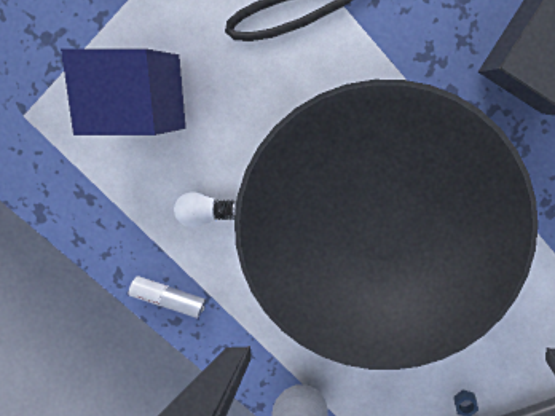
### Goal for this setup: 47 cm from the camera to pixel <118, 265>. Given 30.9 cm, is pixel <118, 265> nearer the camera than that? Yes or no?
no

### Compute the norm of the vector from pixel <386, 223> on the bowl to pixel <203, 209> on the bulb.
roughly 12 cm

